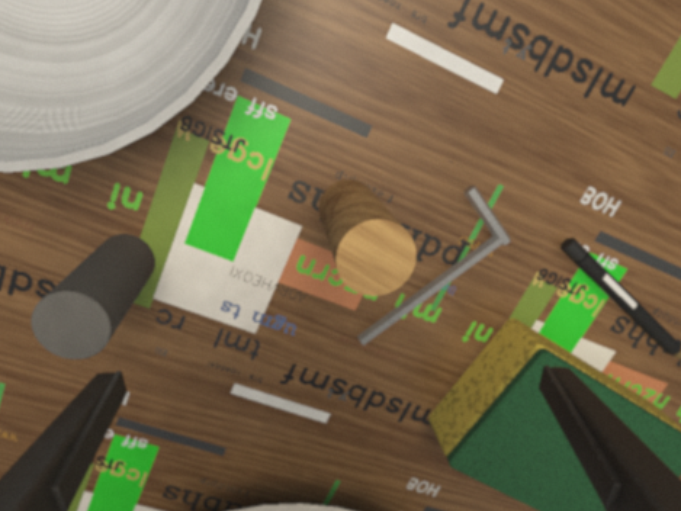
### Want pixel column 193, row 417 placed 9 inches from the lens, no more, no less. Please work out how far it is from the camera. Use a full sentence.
The camera sees pixel column 193, row 417 at a depth of 10 inches.

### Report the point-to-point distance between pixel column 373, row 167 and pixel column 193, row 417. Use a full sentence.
The segment joining pixel column 373, row 167 and pixel column 193, row 417 has a length of 6 inches.

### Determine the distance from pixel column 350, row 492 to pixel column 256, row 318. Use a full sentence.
From pixel column 350, row 492 to pixel column 256, row 318 it is 5 inches.

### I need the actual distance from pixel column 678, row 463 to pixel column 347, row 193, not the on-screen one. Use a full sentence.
The segment joining pixel column 678, row 463 and pixel column 347, row 193 has a length of 9 inches.

